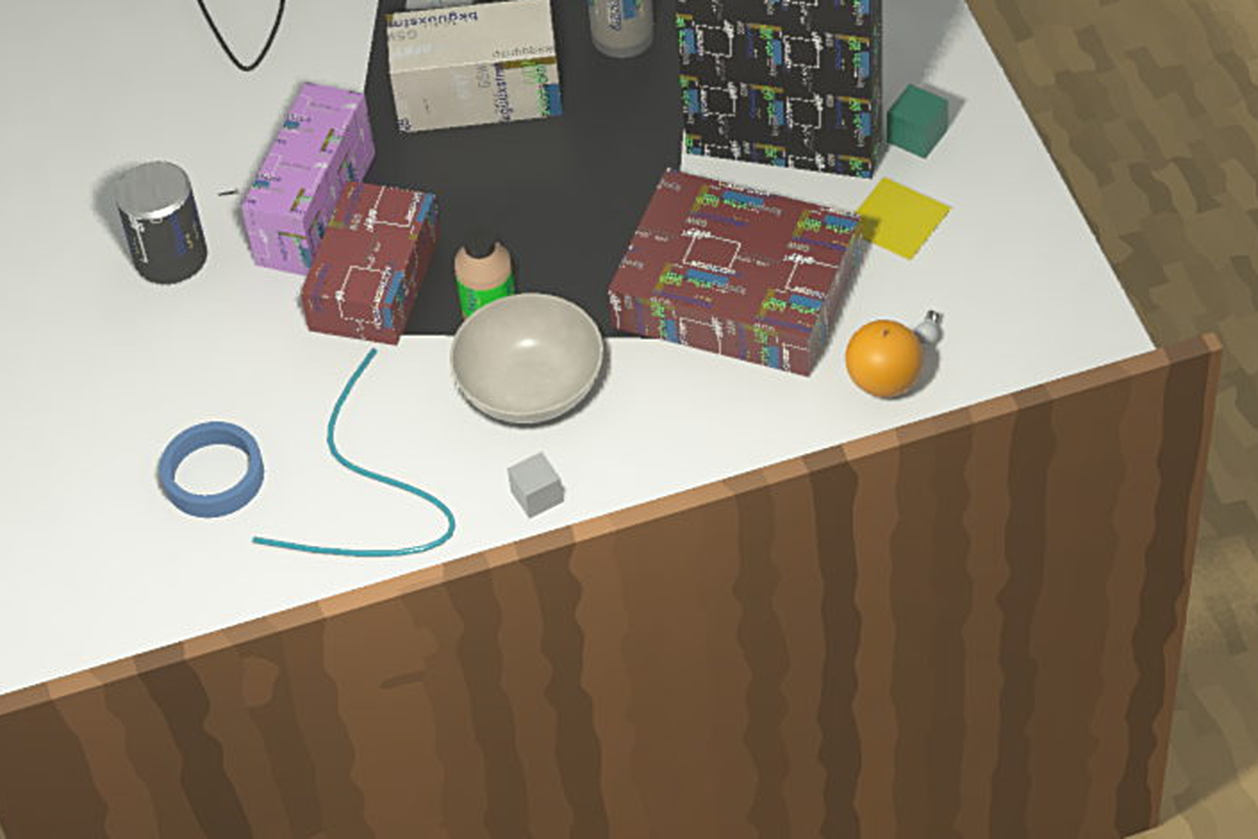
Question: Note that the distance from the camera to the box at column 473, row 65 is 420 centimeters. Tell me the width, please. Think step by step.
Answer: Distance from the camera = 420.0 cm (from the question)
Opposite edges: (392, 73), (555, 55)
Size in the image = √((555 - 392)² + (73 - 55)²) = 164 px
Focal length ≈ 3160 px
Physical size = distance from the camera · size in the image / focal length = 420.0 · 164 / 3160 = 21.8 cm
